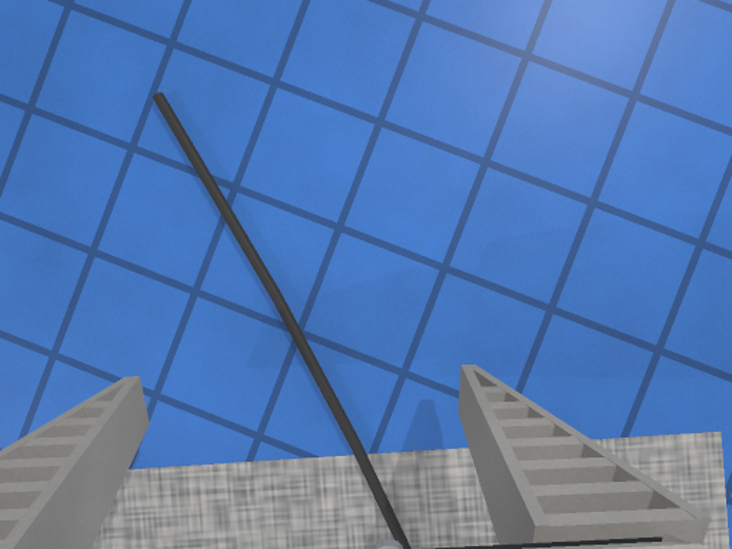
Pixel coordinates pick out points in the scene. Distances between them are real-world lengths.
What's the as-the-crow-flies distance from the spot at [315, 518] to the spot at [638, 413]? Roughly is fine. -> 10 centimeters
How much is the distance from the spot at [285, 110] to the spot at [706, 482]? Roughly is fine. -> 17 centimeters
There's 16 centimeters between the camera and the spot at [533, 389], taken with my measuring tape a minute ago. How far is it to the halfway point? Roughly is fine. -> 8 centimeters
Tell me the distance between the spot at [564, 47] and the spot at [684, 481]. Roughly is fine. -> 14 centimeters
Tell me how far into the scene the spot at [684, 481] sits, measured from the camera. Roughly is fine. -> 16 centimeters
